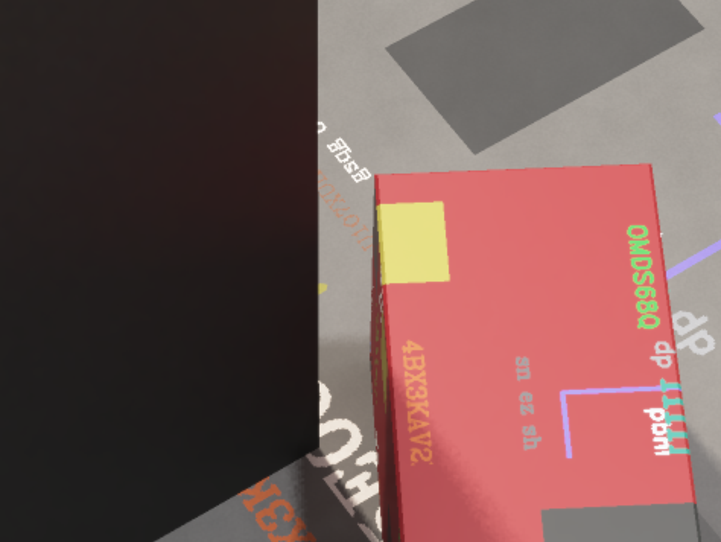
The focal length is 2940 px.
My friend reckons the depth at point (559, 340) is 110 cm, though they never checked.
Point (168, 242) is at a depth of 59.7 cm.
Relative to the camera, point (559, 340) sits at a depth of 63 cm.
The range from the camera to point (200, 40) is 55 cm.
